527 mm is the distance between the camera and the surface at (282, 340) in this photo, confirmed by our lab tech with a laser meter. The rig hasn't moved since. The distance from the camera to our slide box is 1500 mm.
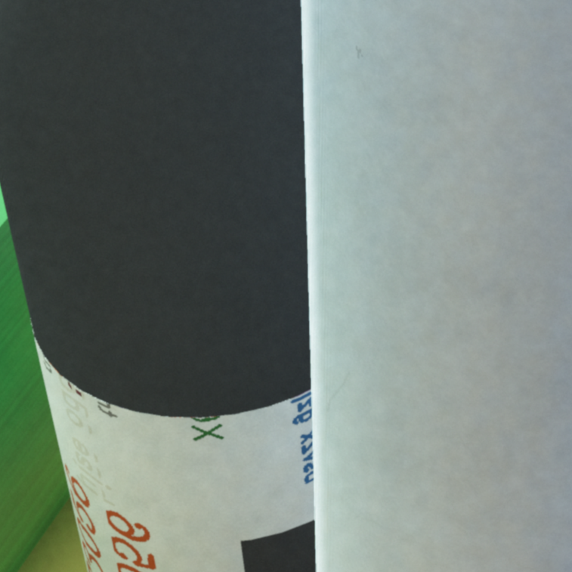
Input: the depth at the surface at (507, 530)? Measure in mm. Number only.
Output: 311
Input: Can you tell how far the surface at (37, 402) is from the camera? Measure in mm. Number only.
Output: 758
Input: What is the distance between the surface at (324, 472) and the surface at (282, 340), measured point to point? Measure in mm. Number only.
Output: 186
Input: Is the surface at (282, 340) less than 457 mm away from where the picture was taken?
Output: No
